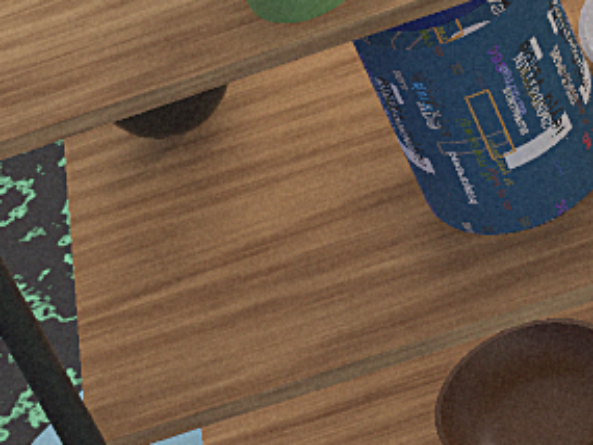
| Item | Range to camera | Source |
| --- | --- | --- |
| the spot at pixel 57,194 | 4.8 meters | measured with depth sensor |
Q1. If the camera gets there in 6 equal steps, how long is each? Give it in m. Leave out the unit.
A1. 0.8

